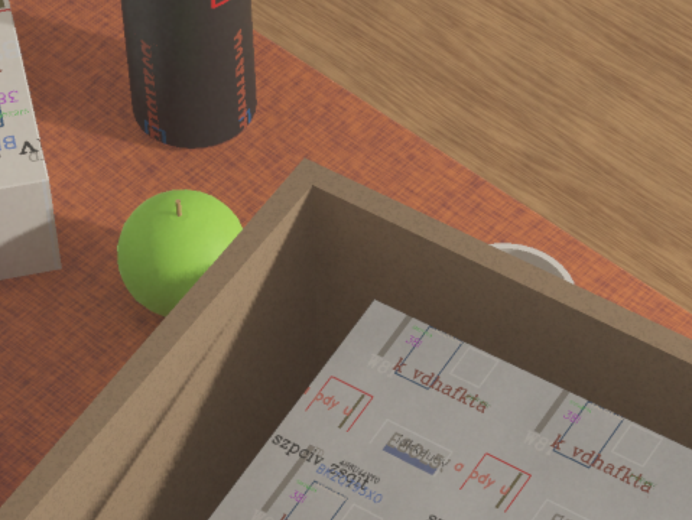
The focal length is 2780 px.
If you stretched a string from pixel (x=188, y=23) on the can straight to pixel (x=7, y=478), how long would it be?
24 centimeters
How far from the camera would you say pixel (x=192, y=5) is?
139 centimeters
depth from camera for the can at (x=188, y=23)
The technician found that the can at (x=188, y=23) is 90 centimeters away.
90 centimeters
